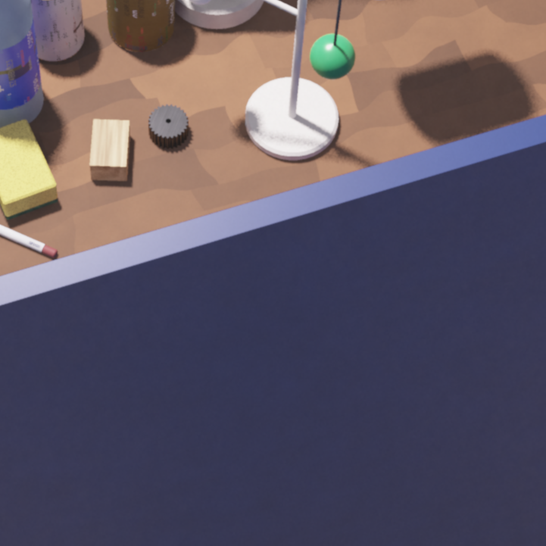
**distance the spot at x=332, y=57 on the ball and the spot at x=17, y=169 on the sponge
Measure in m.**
0.39 meters

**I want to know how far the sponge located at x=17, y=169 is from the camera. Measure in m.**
1.84 meters

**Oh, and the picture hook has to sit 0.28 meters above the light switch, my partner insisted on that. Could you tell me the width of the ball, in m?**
0.04 meters

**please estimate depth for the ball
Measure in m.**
1.64 meters

